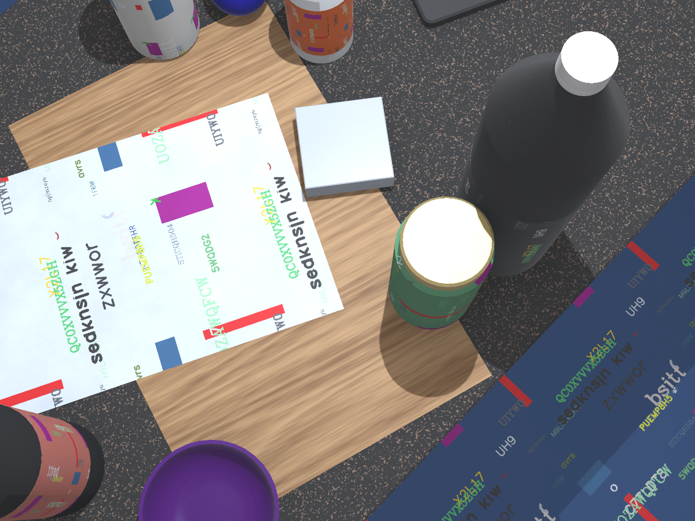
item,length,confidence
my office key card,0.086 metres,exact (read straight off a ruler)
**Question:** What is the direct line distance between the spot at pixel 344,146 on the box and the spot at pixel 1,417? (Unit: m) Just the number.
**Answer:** 0.36

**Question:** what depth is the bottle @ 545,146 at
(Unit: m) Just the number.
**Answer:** 0.52

